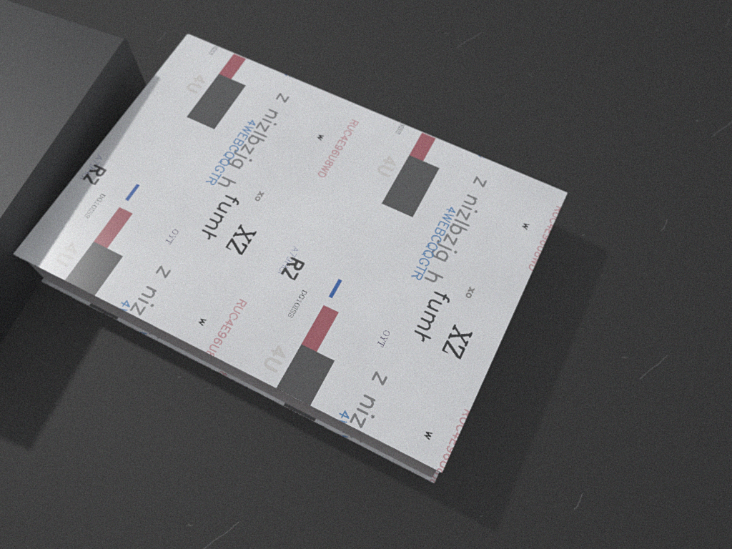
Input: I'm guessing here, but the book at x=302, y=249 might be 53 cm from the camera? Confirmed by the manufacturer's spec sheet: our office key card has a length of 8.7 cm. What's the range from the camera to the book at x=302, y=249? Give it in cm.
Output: 32 cm.
